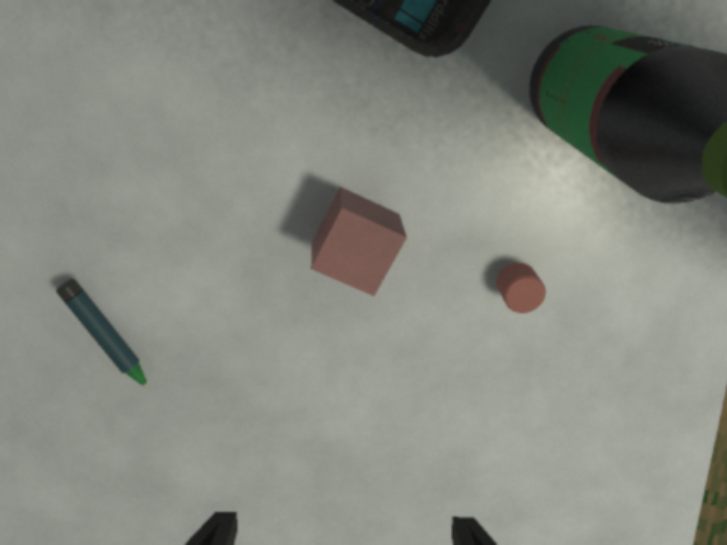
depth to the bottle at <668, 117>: 0.257 m
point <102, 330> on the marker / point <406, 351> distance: 0.192 m
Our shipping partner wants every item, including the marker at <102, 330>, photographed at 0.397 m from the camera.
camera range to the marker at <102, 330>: 0.421 m
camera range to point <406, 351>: 0.454 m
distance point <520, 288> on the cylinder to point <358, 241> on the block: 0.106 m
